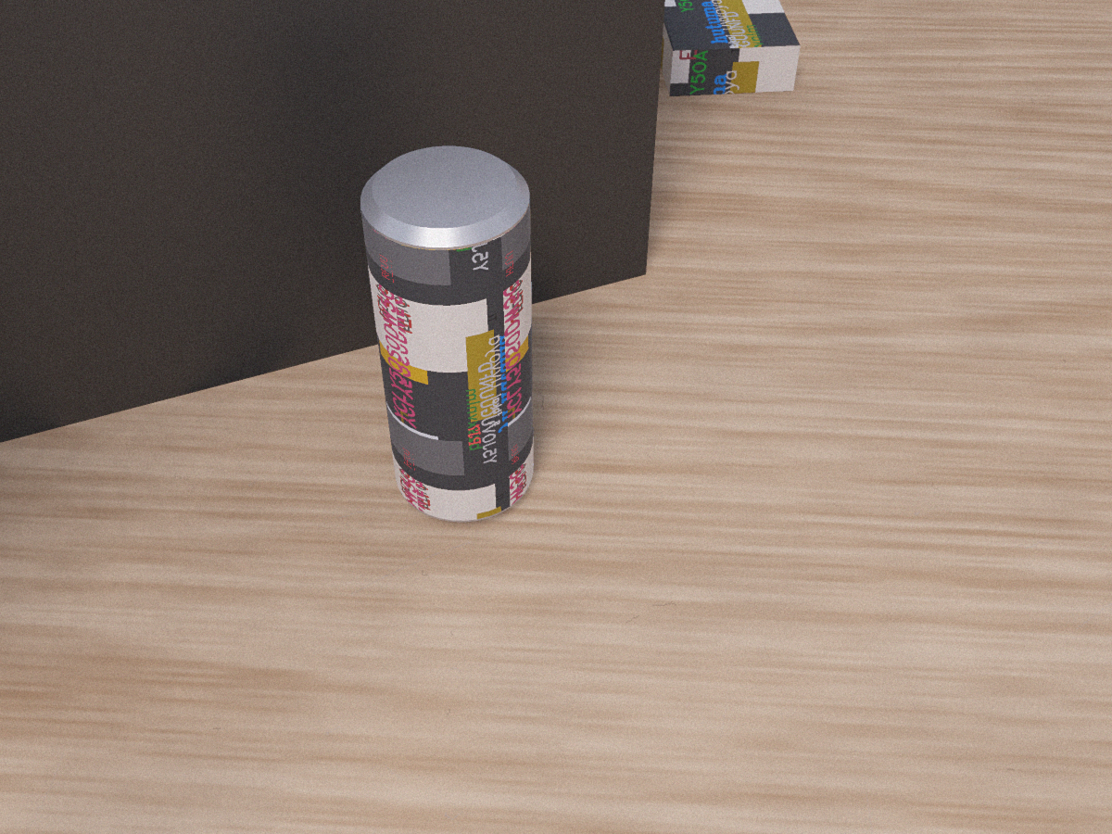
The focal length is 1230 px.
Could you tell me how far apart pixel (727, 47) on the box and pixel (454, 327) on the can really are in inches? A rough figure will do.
14 inches
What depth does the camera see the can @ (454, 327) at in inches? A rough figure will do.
15 inches
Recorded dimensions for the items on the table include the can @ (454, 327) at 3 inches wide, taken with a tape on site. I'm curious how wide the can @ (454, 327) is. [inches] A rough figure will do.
3 inches
